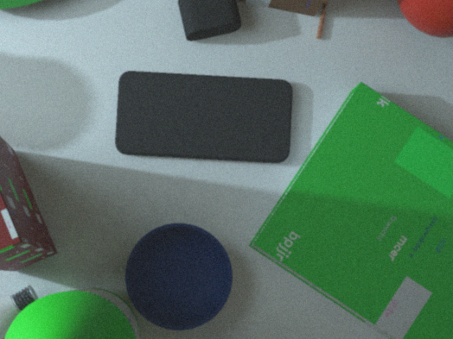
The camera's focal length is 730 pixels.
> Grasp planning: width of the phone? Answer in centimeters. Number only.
6.9
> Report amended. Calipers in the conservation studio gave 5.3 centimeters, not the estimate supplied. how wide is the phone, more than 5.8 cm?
No.
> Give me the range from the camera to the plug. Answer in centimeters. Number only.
45.1
